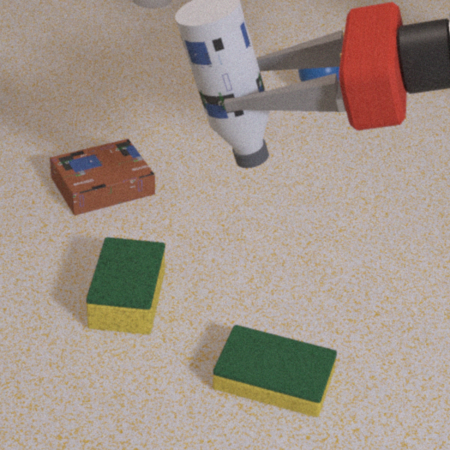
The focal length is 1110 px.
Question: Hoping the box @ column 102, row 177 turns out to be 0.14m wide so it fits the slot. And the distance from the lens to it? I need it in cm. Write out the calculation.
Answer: Physical size: about 9.7 cm
Edges: (58, 187), (146, 164)
Size in the image = sqrt((146 - 58)^2 + (187 - 164)^2) = 91 px
Depth = focal length * physical size / size in the image = 1110 * 9.7 / 91 = 118.3 cm
